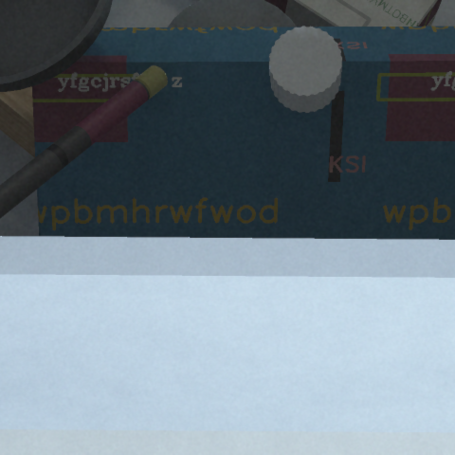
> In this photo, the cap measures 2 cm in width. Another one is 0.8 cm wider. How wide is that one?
Going by the figure you gave, it's 2.8 cm.
